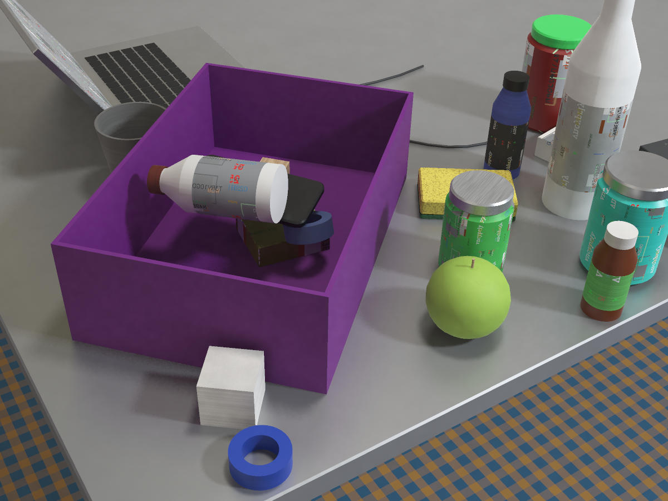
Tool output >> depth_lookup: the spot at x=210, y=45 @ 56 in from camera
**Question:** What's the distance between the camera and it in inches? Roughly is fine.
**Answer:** 56 in.

